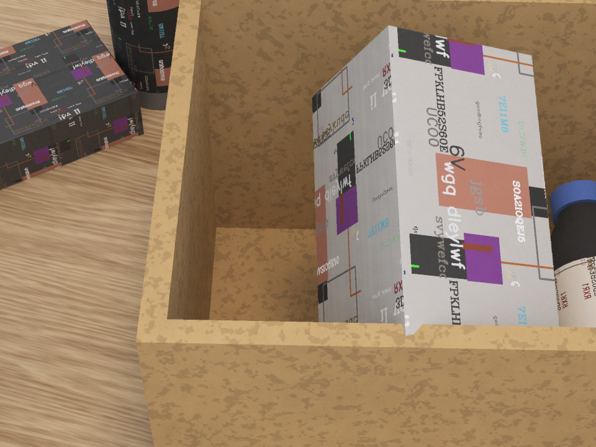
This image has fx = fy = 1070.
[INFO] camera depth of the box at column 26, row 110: 63cm
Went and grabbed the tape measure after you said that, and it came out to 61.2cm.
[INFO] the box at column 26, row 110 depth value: 61.2cm
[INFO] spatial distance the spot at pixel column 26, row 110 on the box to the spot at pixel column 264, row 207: 15cm
